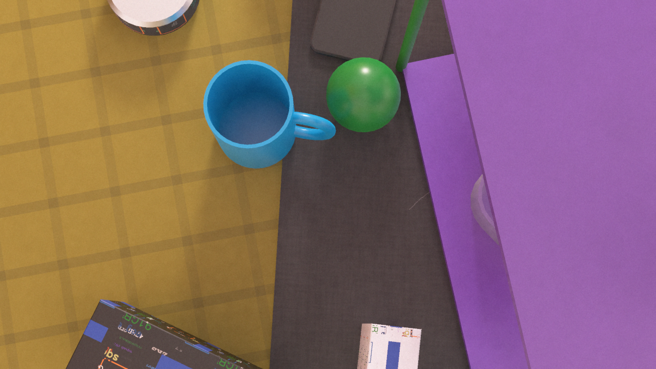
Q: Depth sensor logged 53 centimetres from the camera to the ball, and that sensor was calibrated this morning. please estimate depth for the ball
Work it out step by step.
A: Depth = 53.0 cm (given)
There's nothing to calculate: the depth is 53.0 cm.
